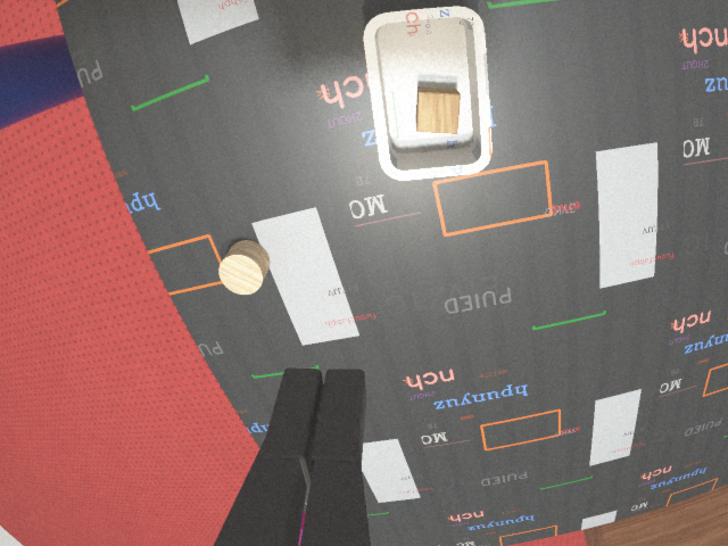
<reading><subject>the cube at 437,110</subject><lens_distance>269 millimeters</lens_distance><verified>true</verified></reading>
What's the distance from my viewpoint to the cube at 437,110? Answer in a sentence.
Seen from the camera, the cube at 437,110 lies at a depth of 269 millimeters.

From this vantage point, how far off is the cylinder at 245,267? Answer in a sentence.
The cylinder at 245,267 has a depth from the camera of 340 millimeters.

